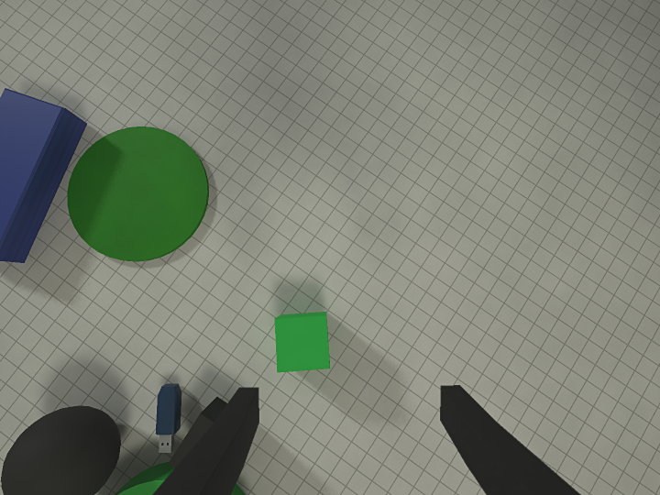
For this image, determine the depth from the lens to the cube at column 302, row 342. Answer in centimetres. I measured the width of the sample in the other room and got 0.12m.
21.4
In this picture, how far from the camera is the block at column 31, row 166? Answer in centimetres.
23.2
